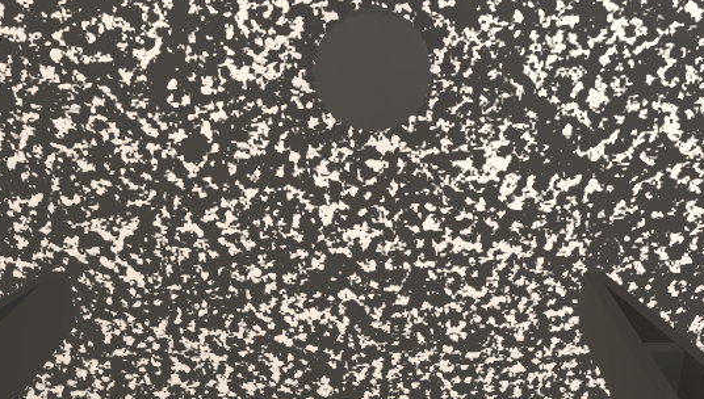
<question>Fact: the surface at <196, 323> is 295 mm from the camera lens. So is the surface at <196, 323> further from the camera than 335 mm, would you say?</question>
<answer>no</answer>
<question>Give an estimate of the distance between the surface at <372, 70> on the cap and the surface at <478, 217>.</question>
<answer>roughly 75 mm</answer>
